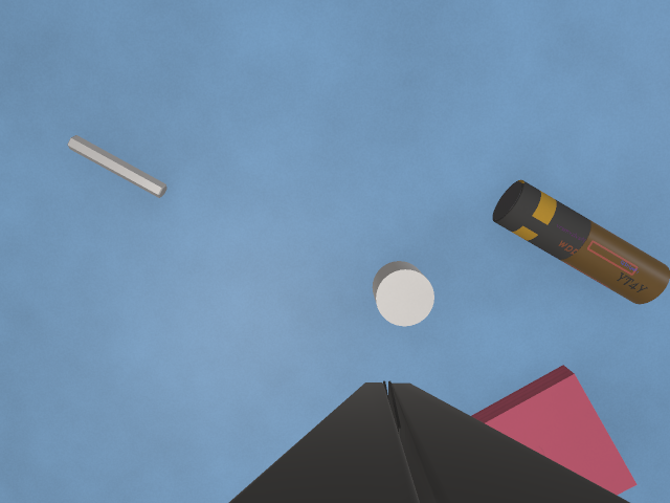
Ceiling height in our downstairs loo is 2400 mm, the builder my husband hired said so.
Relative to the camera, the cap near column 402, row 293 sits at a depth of 166 mm.
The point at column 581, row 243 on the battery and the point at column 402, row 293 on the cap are 67 mm apart.
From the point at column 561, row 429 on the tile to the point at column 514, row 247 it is 77 mm.
